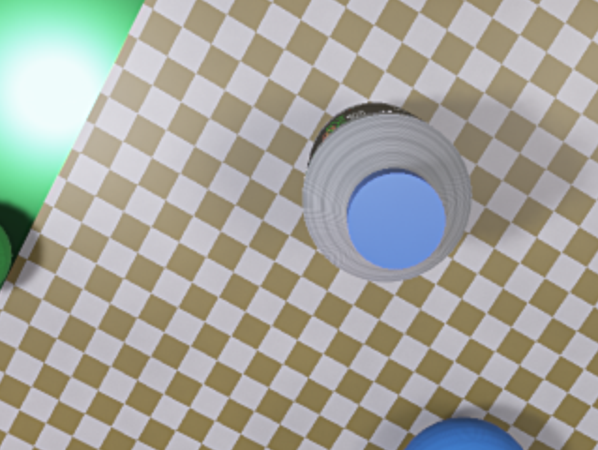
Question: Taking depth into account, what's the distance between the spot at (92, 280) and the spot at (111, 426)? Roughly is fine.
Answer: 0.08m

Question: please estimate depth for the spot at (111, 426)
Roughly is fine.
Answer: 0.39m

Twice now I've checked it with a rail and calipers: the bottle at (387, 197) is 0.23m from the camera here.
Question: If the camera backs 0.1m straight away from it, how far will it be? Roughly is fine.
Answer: 0.33m

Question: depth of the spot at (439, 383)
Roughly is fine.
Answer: 0.37m

